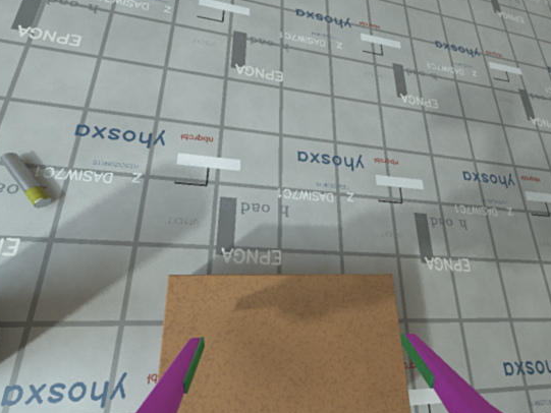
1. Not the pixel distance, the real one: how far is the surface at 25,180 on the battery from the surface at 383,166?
approx. 29.5 cm
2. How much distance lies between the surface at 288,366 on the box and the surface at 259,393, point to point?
approx. 1.9 cm
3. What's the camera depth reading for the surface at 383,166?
approx. 26.8 cm
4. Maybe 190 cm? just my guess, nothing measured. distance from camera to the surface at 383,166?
approx. 26.8 cm
